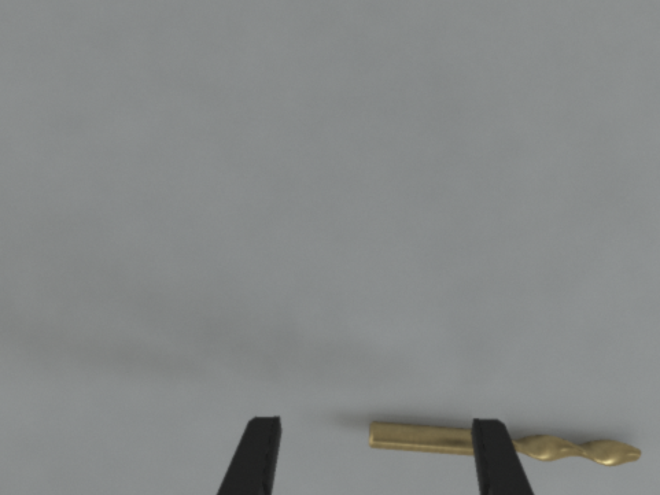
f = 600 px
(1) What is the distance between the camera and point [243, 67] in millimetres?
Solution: 93
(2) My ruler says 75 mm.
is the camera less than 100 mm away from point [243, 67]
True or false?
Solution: true
